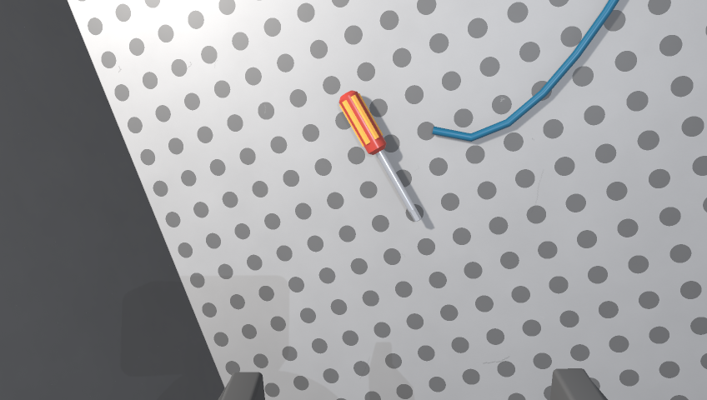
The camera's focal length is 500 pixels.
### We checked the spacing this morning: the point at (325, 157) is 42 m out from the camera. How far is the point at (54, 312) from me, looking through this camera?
Approximately 48 cm.

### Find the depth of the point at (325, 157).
I think there's been a mix-up: it looks like 42 cm, not 42 m.

